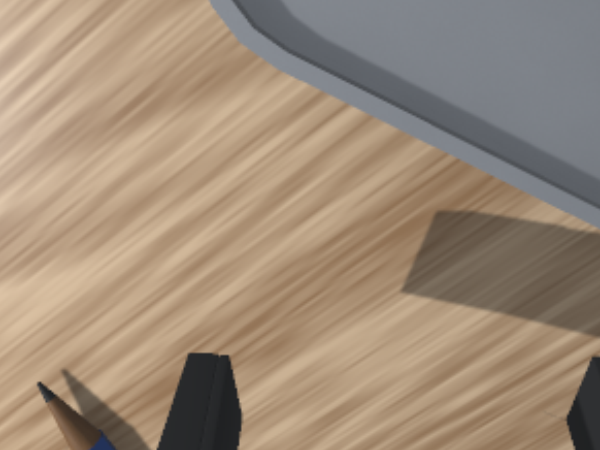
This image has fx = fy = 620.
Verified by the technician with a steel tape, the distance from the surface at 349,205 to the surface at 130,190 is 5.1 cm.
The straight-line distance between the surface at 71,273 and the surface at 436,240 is 8.9 cm.
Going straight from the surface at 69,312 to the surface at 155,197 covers 3.9 cm.
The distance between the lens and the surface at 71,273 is 15.5 cm.
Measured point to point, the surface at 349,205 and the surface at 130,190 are 5.1 cm apart.
